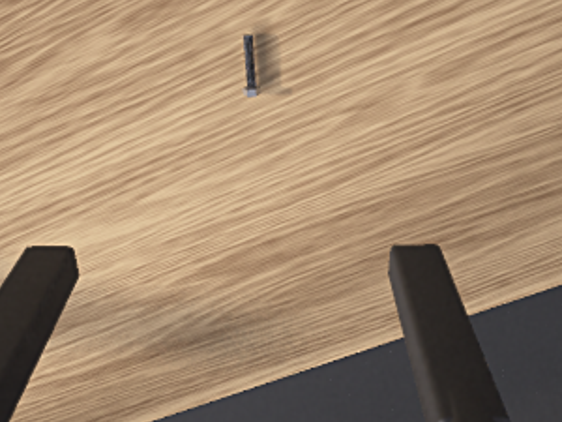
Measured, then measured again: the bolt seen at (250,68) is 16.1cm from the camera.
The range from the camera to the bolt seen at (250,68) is 16.1cm.
